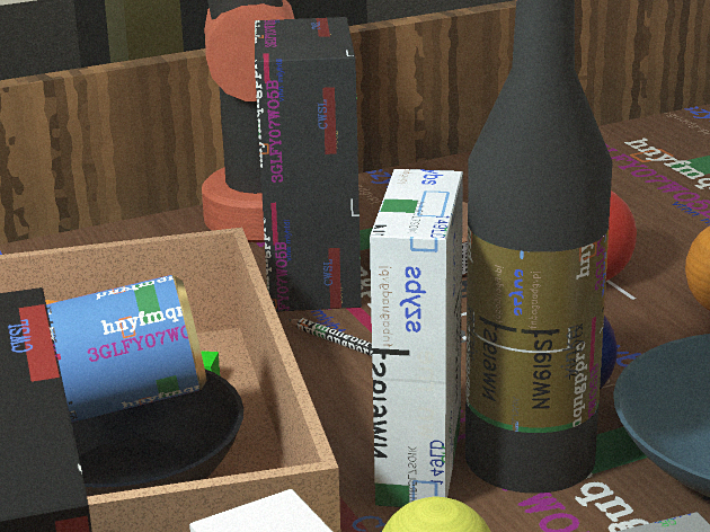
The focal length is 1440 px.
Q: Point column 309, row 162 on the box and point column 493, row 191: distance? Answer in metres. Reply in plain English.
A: Roughly 0.252 m in a straight line.
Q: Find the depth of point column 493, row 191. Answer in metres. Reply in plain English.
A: Around 0.747 m.
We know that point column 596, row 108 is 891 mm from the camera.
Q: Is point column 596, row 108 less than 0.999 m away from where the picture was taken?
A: Yep.
